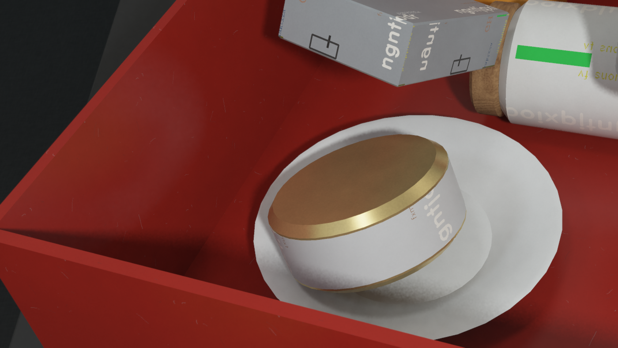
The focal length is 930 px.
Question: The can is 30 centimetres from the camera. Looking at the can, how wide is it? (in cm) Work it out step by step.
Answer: Distance ~ 30.0 cm (as stated)
Edges: (280, 249), (456, 179)
Apparent size = sqrt((456 - 280)**2 + (249 - 179)**2) = 189 px
Physical size = distance * apparent size / focal length = 30.0 * 189 / 930 = 6.1 cm
